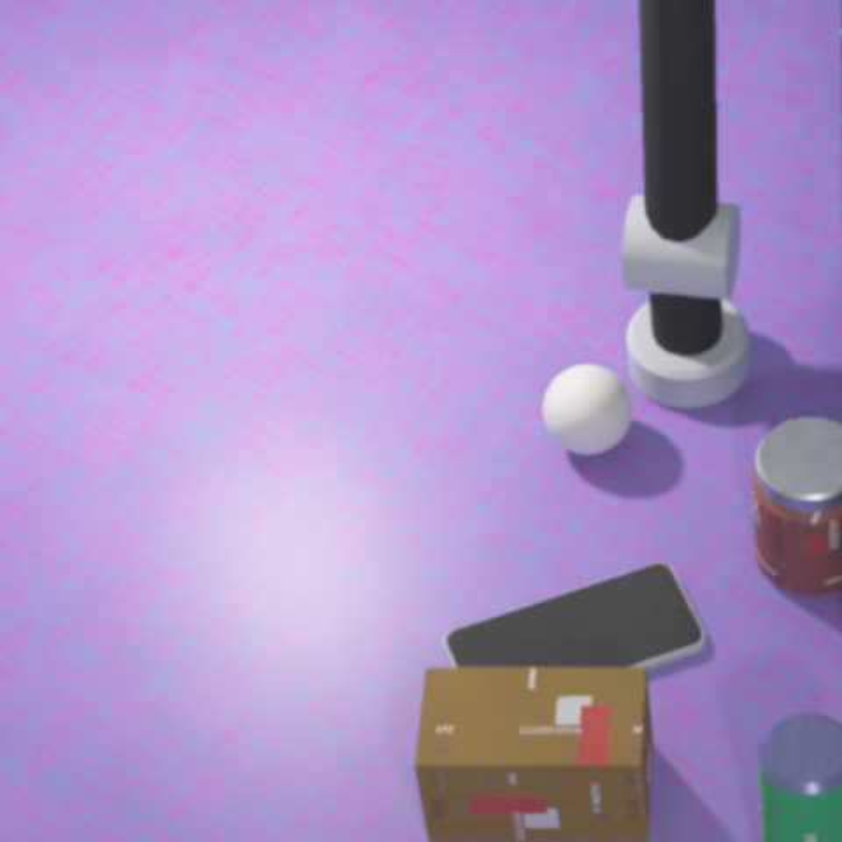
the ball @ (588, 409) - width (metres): 0.05
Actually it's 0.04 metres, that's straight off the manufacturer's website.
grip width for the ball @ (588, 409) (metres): 0.04
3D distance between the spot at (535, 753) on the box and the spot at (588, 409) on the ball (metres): 0.21
